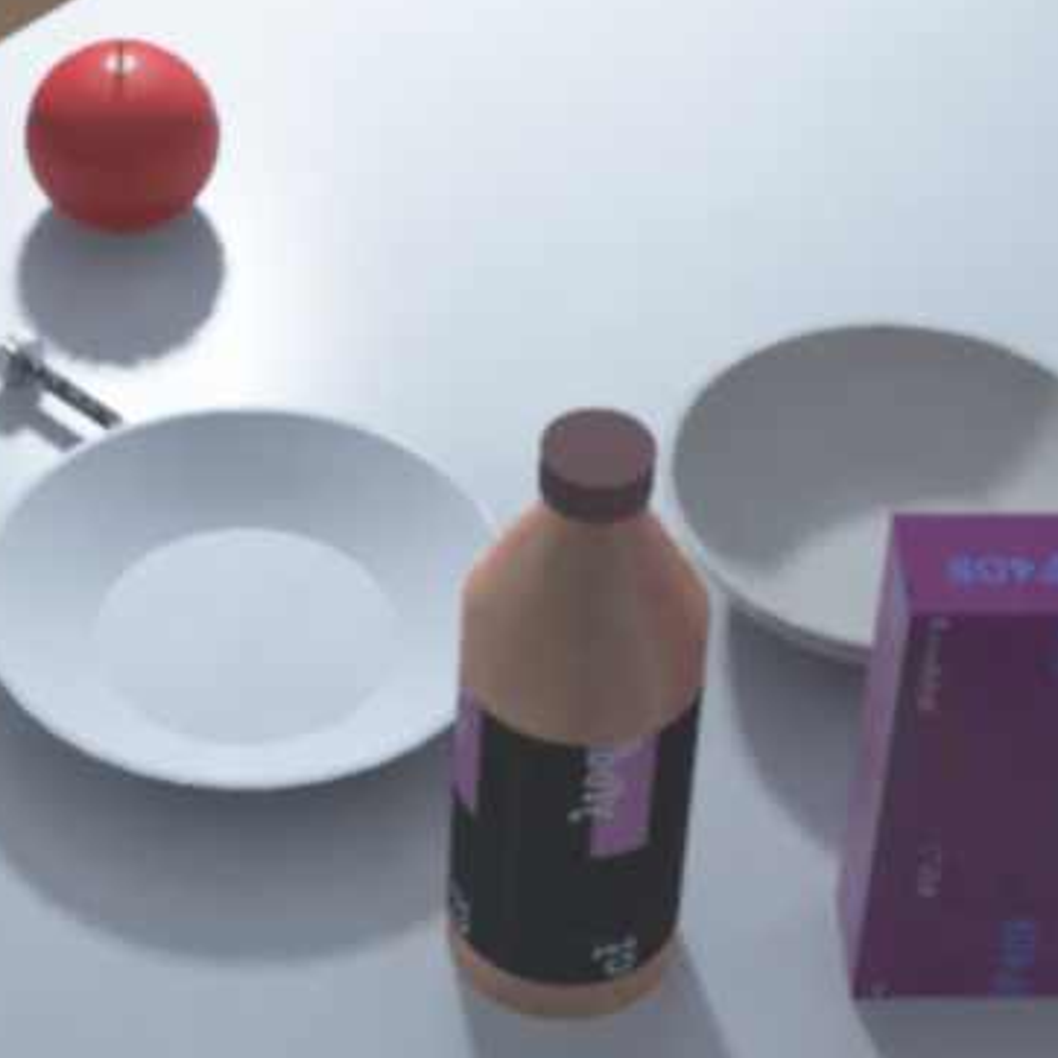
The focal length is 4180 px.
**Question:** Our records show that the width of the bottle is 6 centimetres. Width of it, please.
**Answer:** 6 centimetres

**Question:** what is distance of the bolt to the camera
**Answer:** 127 centimetres

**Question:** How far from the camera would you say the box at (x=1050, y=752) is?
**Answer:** 104 centimetres

